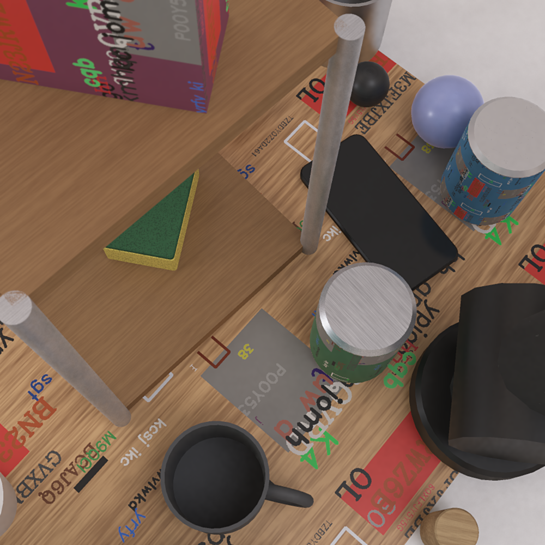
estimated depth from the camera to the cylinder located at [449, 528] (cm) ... 61
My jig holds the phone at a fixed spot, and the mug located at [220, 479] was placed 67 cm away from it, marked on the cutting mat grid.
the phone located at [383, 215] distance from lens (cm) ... 75
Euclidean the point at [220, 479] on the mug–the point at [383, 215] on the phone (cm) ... 28
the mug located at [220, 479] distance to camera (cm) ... 67
